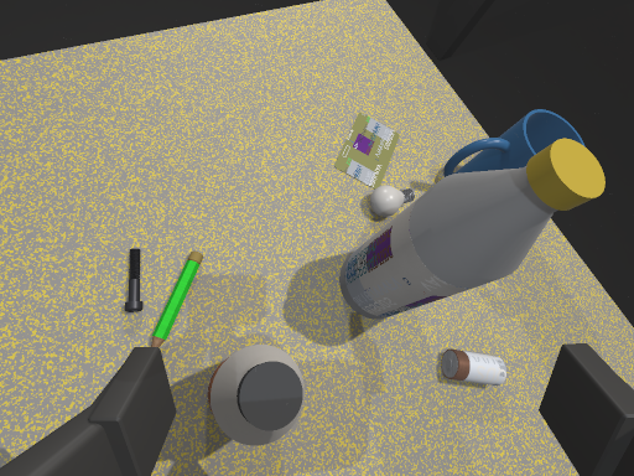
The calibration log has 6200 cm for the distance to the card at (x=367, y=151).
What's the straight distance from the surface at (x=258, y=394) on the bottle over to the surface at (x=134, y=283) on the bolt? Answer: approximately 16 cm
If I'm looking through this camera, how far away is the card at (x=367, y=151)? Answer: About 40.3 cm, going by the photo. Is 6200 cm a typo?
